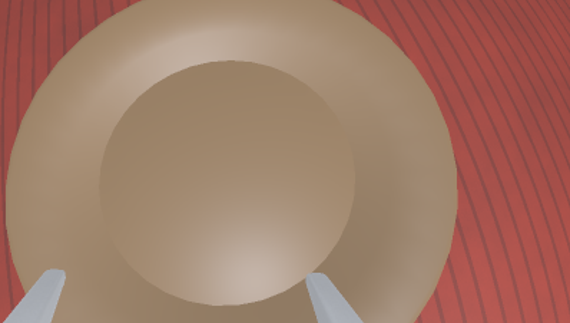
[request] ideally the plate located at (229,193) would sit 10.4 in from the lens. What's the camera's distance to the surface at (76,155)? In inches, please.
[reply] 8.1 in
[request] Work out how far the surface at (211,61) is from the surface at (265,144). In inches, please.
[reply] 2.5 in
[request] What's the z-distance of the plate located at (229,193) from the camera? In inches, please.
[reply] 8.2 in
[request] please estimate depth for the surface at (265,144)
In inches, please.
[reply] 8.6 in
